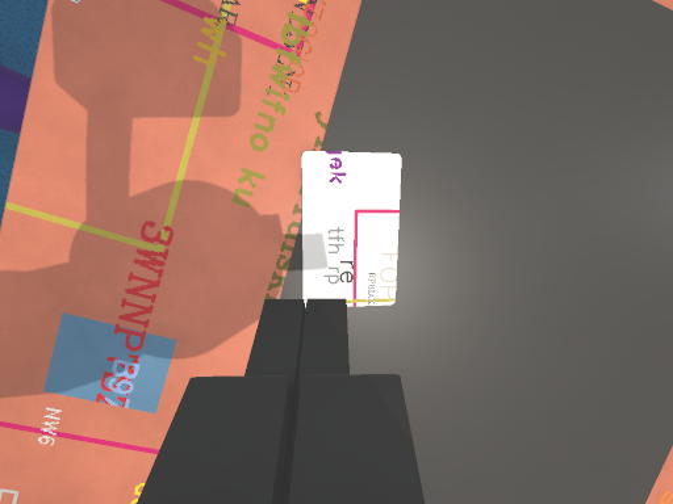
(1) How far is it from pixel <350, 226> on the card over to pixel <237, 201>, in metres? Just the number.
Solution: 0.062
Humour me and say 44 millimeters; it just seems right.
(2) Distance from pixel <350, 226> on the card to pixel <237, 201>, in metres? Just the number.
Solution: 0.062
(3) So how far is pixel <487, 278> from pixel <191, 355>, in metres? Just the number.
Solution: 0.178
